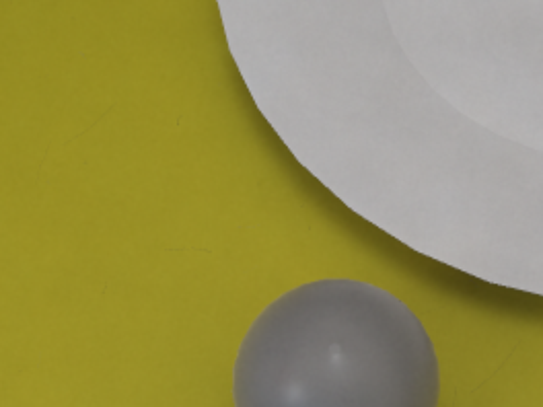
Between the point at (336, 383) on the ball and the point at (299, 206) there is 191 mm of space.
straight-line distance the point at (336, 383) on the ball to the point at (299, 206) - 191 mm
